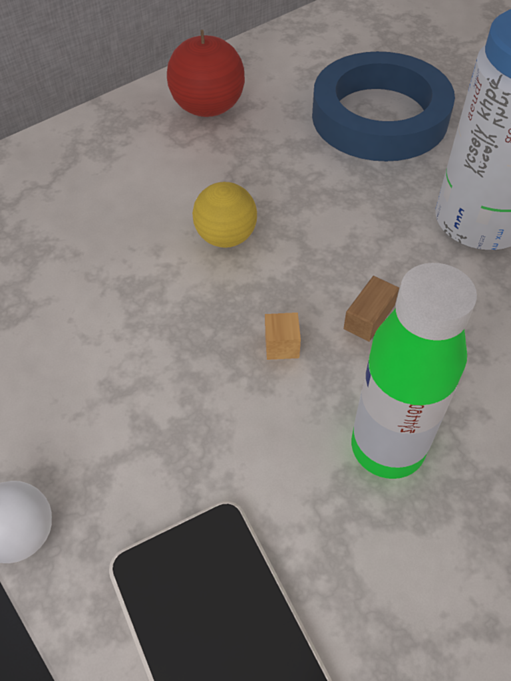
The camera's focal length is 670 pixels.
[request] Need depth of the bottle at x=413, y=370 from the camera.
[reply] approx. 28.5 cm
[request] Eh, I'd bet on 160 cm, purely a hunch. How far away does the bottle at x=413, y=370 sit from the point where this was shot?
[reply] approx. 28.5 cm
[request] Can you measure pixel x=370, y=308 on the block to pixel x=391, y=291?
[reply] approx. 1.9 cm
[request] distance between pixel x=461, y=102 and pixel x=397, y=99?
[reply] approx. 5.3 cm
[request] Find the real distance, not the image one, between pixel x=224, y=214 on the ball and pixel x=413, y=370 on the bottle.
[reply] approx. 19.7 cm
